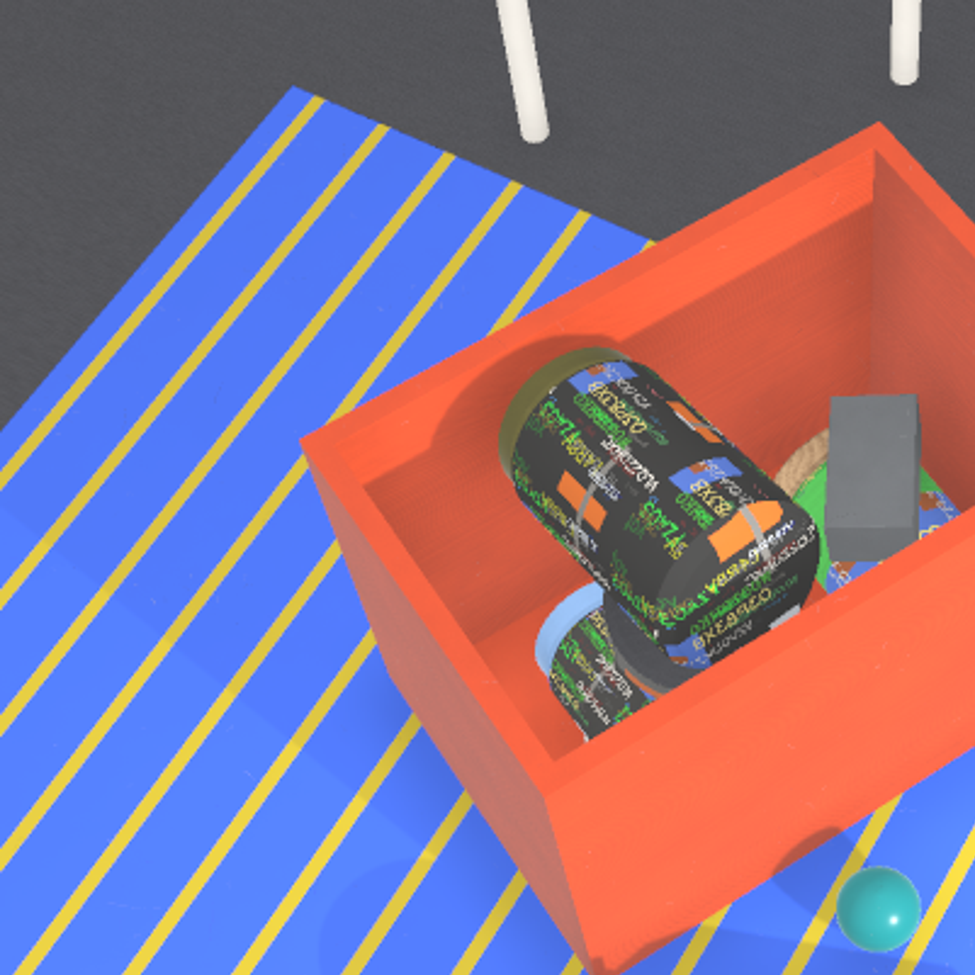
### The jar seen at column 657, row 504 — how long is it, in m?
0.154 m.

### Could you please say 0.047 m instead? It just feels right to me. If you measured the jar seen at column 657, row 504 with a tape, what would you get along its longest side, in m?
0.154 m.

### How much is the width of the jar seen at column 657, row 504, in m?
0.079 m.

